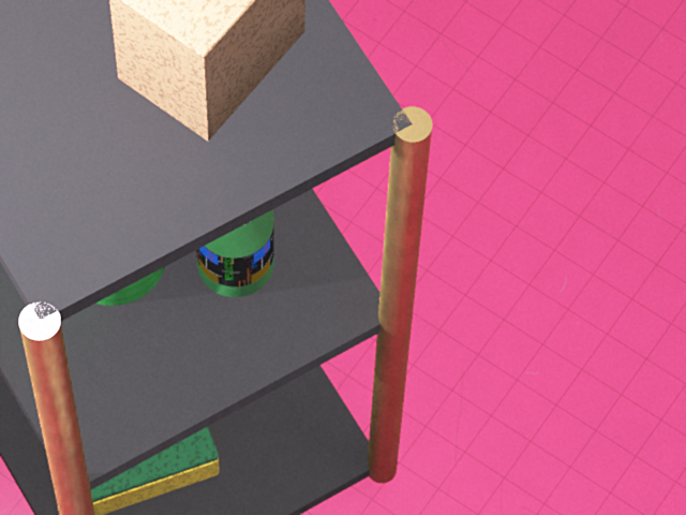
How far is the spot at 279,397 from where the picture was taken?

approximately 6.3 feet

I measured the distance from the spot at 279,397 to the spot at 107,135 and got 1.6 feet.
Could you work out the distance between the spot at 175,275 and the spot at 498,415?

approximately 1.1 feet

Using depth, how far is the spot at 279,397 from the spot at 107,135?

1.6 feet

